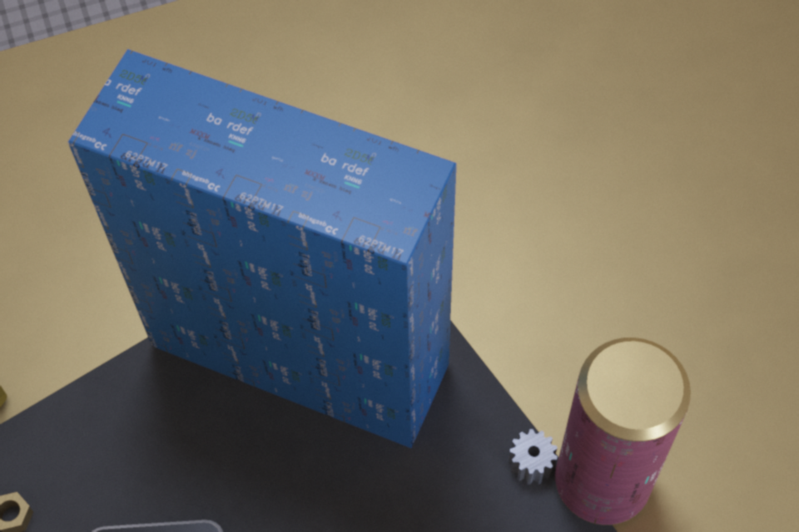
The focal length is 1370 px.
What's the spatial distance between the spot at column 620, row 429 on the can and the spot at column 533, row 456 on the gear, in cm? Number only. 14
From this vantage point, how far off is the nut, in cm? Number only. 74.5
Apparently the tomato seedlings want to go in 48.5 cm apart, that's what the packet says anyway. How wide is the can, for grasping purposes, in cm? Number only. 5.1
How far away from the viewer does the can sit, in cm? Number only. 63.3
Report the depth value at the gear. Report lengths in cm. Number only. 76.6
